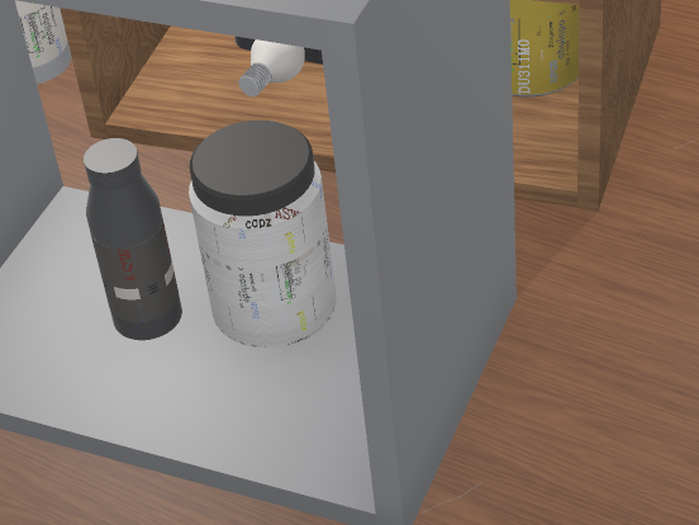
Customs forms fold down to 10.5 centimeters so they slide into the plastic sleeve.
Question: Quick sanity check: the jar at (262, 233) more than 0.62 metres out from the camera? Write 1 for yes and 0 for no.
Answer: 1

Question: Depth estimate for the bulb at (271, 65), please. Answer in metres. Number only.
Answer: 1.137

